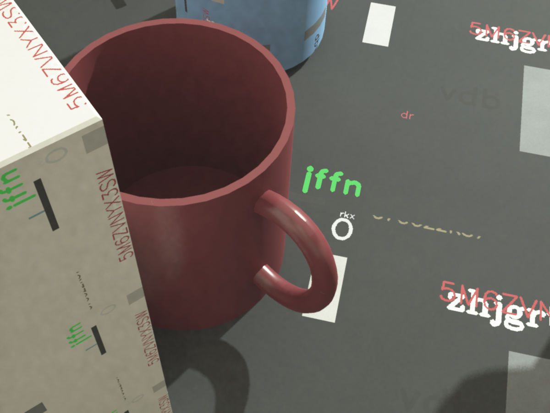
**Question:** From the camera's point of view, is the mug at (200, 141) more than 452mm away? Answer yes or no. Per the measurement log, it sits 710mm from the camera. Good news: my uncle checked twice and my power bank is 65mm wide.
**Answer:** yes

